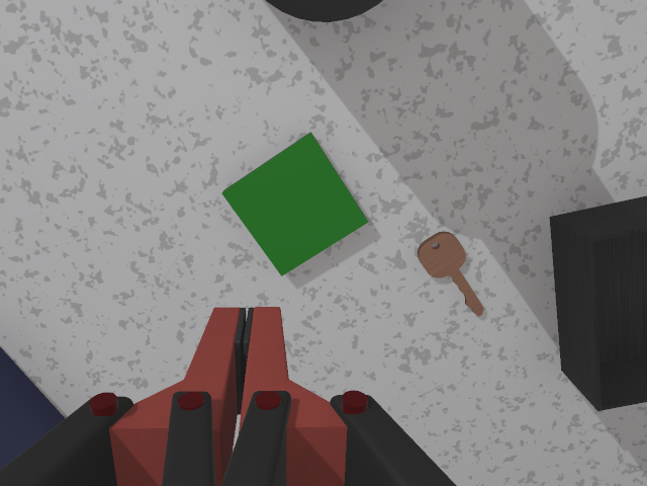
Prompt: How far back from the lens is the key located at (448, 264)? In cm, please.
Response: 27.9 cm

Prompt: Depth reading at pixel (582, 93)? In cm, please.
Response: 25.8 cm

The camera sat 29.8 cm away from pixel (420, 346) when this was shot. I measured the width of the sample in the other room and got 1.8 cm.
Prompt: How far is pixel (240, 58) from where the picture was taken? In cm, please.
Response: 24.4 cm

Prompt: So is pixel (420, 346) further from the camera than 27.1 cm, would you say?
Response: yes

